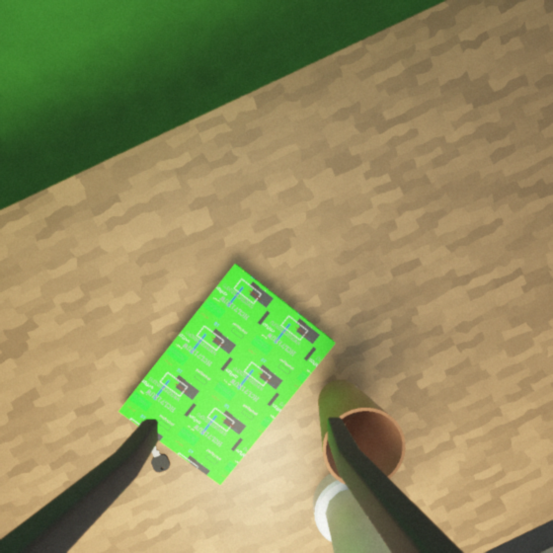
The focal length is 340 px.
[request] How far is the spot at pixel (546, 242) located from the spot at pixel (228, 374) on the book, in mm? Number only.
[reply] 422
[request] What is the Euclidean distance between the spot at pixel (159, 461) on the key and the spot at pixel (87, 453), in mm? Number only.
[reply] 89
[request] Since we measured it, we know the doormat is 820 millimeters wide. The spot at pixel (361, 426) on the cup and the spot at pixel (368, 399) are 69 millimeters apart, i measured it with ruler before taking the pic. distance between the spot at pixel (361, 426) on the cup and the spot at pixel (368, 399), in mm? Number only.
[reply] 69
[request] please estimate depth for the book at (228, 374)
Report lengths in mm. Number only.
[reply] 402
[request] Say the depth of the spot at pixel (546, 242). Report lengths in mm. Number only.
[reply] 422
